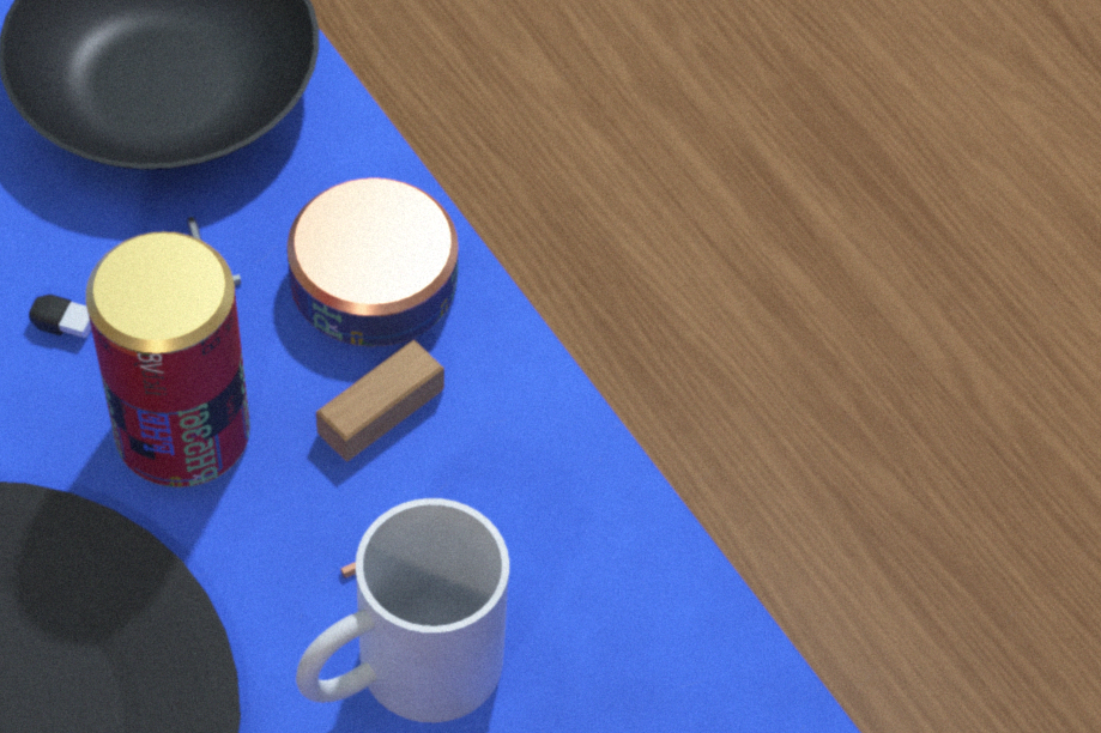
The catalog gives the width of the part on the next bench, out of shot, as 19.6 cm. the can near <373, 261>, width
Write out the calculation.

Depth ≈ 115.5 cm
Endpoints: (288, 261), (458, 261)
Apparent size = 458 - 288 = 170 px
Focal length ≈ 2350 px
Actual size = depth × apparent size / focal length = 115.5 × 170 / 2350 = 8.4 cm
